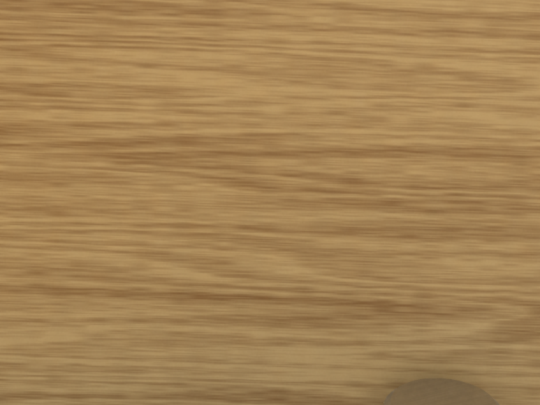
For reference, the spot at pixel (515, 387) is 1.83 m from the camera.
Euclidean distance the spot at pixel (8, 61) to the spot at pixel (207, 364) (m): 0.32
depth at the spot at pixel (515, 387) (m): 1.83
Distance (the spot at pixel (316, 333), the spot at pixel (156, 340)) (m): 0.14
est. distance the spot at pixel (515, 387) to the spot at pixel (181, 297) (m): 0.31
